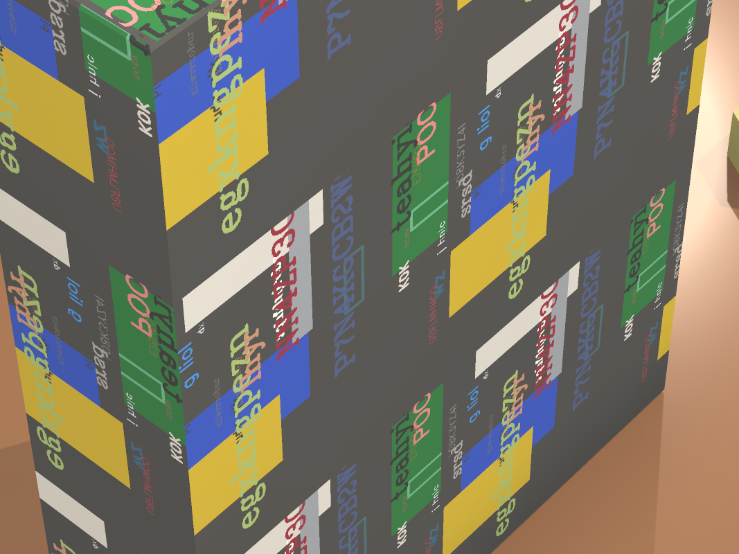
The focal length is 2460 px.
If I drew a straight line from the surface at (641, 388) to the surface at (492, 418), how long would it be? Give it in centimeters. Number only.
9.1
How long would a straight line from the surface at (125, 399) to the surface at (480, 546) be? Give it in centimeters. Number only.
18.6
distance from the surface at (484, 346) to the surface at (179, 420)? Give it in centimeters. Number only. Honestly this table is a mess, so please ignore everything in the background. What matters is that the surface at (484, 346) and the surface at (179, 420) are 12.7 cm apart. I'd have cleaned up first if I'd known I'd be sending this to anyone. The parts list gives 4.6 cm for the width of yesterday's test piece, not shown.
12.7
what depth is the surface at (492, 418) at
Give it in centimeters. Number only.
68.7
